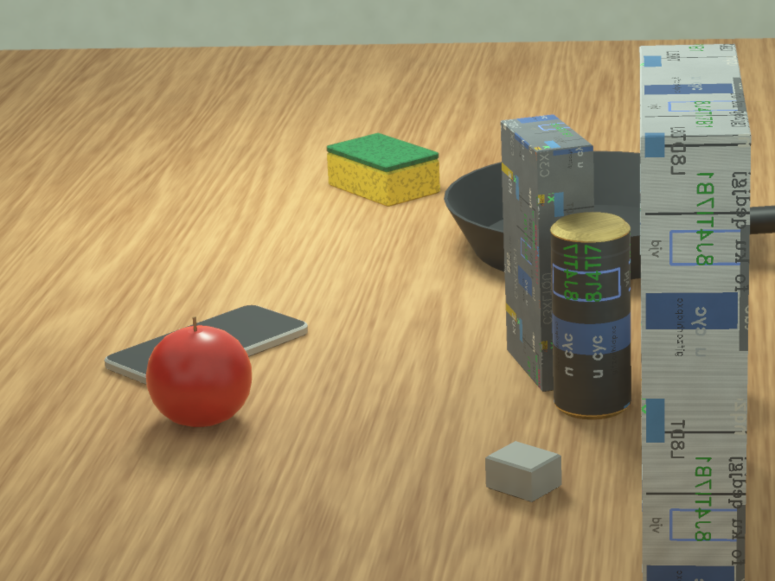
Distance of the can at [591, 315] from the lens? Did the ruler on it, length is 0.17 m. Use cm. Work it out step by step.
True size ~ 17.0 cm (given)
Endpoints: (590, 212), (591, 418)
Size in pixels = sqrt((591 - 590)**2 + (418 - 212)**2) = 206 px
Focal length ~ 2190 px
Depth = focal length * true size / size in pixels = 2190 * 17.0 / 206 = 180.7 cm
